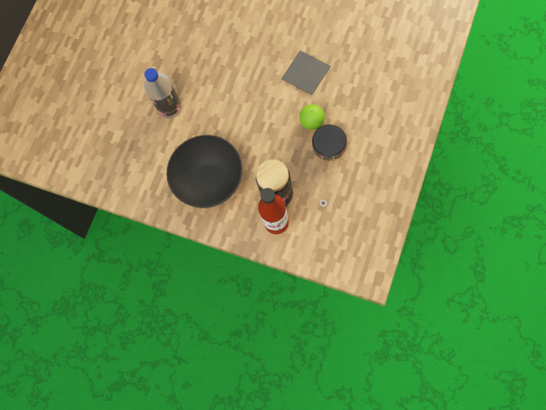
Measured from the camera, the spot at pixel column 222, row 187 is 5 feet away.
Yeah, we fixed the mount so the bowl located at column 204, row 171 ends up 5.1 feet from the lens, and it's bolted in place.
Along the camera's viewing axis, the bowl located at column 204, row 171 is 5.1 feet out.
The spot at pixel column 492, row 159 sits 8 feet from the camera.
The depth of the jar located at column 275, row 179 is 4.5 feet.
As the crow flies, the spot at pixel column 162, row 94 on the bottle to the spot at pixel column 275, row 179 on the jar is 1.2 feet.
